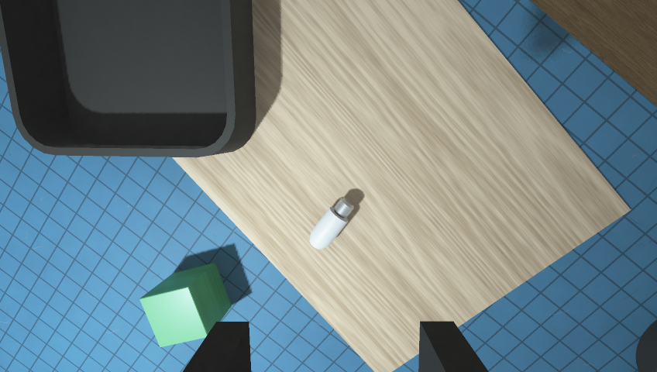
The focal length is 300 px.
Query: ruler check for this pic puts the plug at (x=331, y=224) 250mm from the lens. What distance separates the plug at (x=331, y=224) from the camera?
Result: It's 250mm away.
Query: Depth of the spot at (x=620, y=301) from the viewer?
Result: Depth: 257mm.
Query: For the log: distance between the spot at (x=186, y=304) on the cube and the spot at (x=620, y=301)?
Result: Straight line: 368mm.
